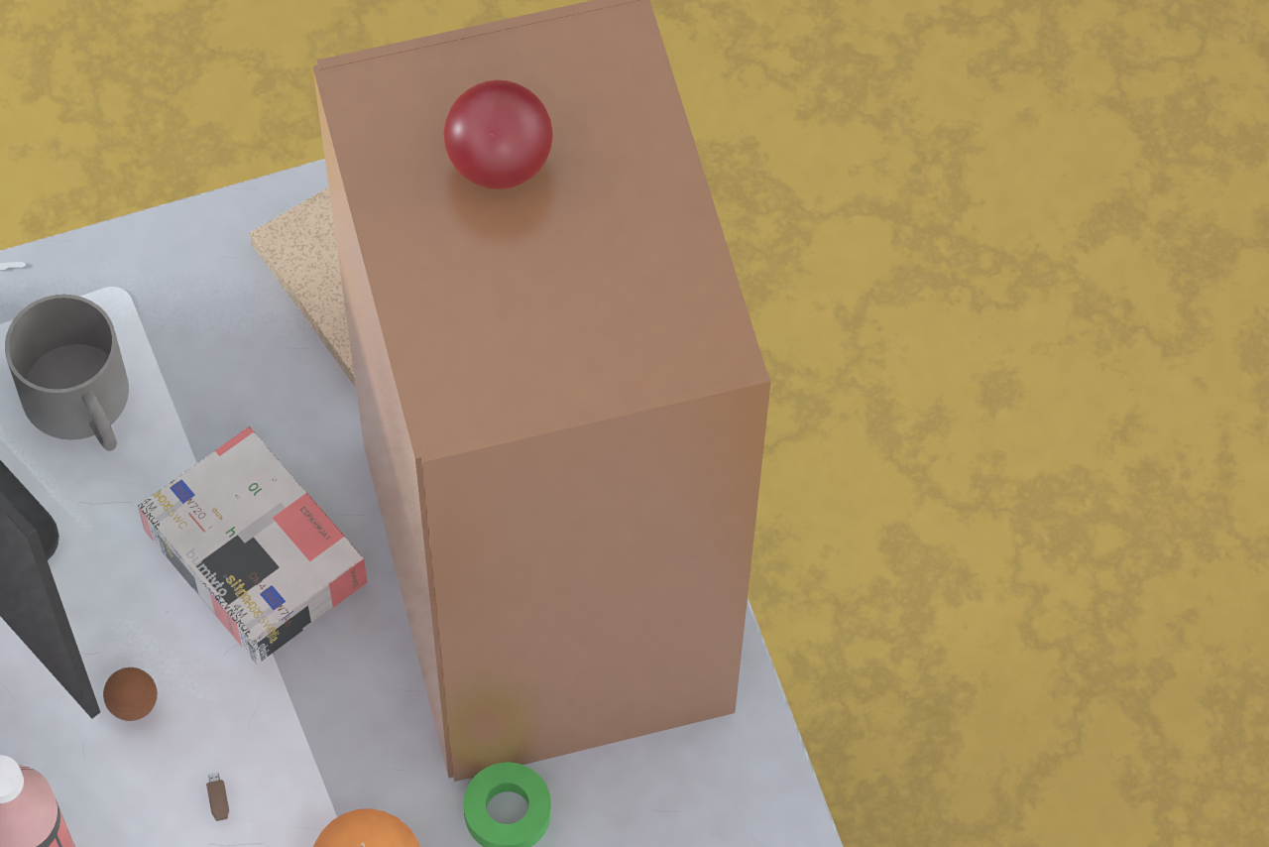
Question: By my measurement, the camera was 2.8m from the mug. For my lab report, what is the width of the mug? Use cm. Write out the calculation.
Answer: Depth ≈ 280.0 cm, as given
Opposite edges: (16, 390), (122, 362)
Size in pixels = √((122 − 16)² + (390 − 362)²) = 110 px
Focal length ≈ 3430 px
Physical size = depth × size in pixels / focal length = 280.0 × 110 / 3430 = 9.0 cm
